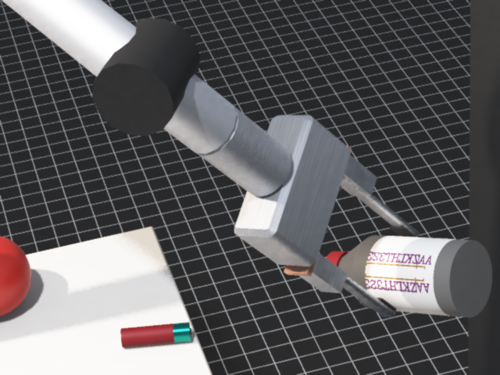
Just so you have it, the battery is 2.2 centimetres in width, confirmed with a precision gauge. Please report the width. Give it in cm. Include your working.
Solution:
Real size = 2.2 cm, as given
There's nothing to calculate: the width is 2.2 cm.
